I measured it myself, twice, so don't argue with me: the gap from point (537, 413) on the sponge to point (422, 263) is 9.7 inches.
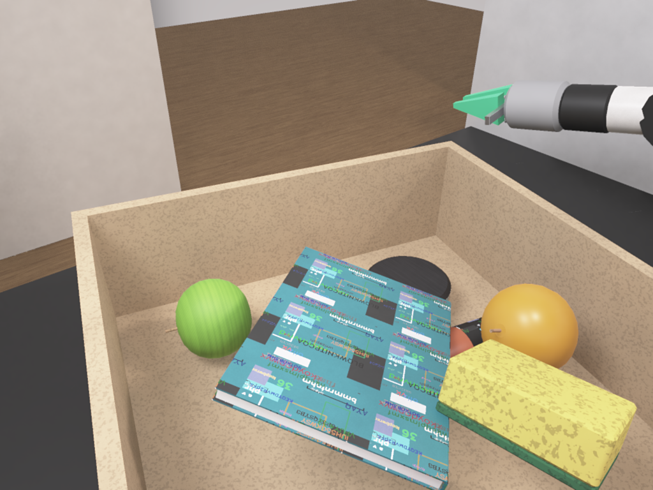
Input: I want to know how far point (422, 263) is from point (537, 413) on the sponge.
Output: 9.7 inches
